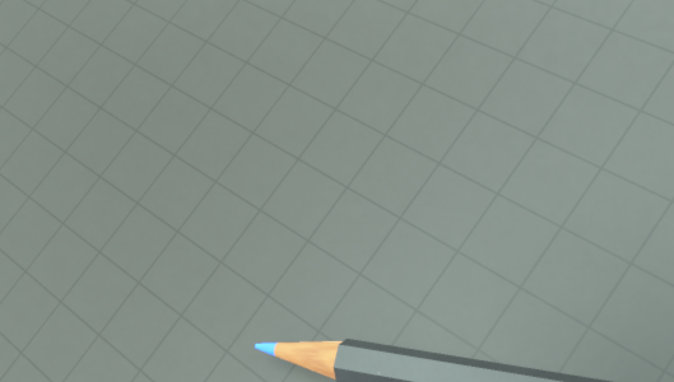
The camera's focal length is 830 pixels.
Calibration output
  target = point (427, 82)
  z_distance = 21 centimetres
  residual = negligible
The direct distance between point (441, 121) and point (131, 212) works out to 8.5 centimetres.
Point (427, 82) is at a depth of 21 centimetres.
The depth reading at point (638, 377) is 16.6 centimetres.
